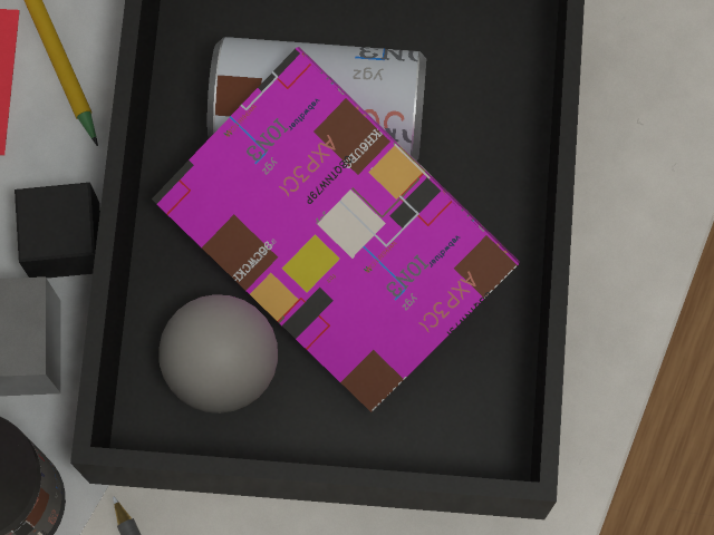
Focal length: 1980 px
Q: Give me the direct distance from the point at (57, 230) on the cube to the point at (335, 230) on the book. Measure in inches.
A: Approx. 6.2 inches.
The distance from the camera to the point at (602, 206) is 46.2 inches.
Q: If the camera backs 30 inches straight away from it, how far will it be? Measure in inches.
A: 76.2 inches.
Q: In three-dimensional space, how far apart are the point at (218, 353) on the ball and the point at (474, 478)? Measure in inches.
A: Approx. 6.1 inches.
